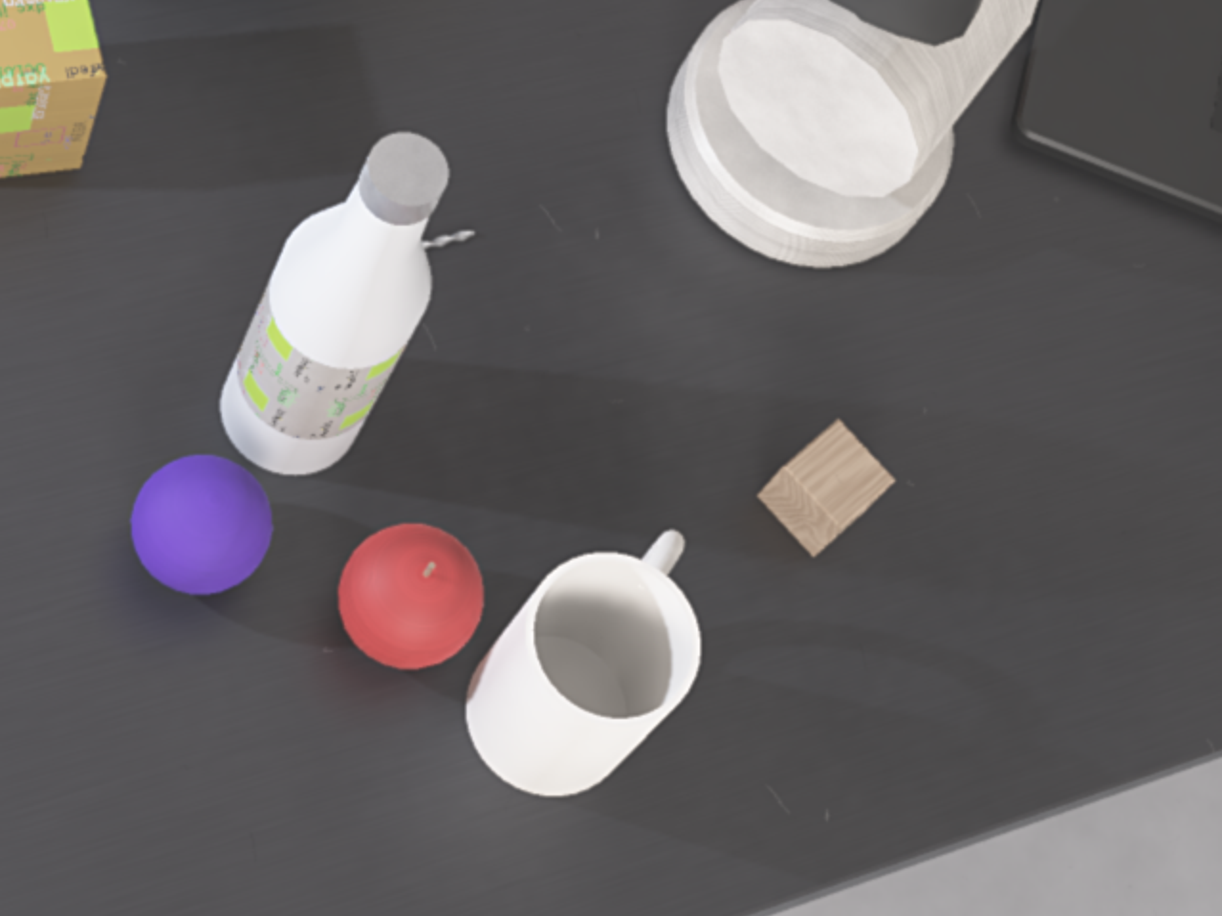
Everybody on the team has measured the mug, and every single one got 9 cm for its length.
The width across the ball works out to 4 cm.
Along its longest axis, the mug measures 9 cm.
